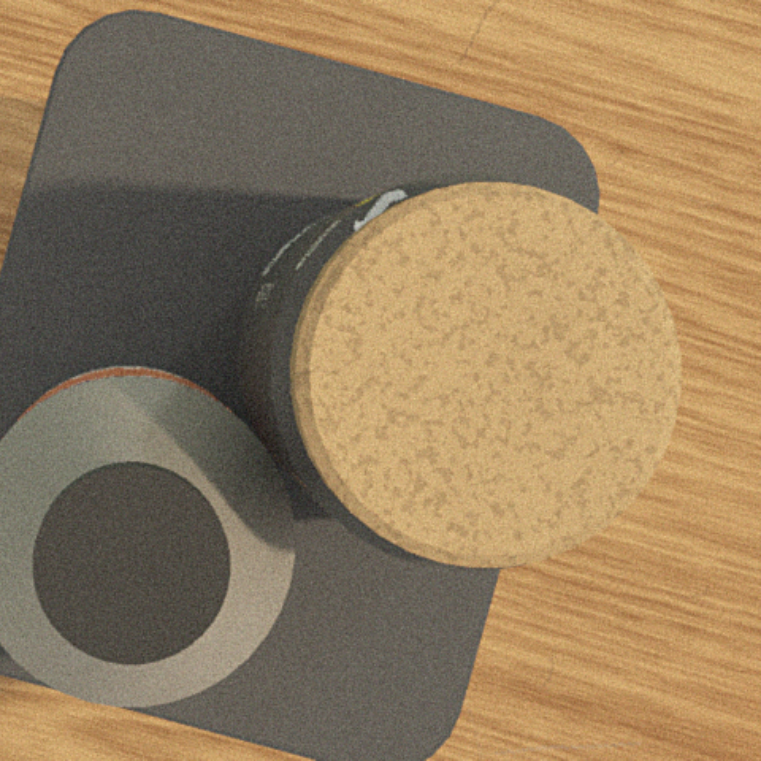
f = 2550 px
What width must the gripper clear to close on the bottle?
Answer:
2.1 in
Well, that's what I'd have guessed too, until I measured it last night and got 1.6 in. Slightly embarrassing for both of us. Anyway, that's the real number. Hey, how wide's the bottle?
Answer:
1.6 in
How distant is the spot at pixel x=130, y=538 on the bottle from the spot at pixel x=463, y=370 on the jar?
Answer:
1.7 in
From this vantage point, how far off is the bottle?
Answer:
11.4 in
